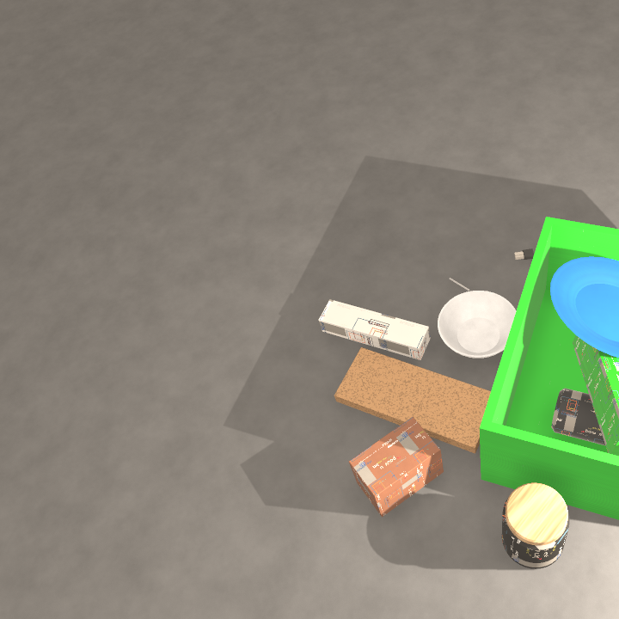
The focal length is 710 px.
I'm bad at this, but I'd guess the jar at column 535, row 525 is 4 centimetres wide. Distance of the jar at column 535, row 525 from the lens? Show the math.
Actual size ≈ 8.3 cm
Endpoints: (502, 526), (568, 526)
Apparent size = 568 - 502 = 66 px
Depth = focal length · actual size / apparent size = 710 · 8.3 / 66 = 89.3 cm
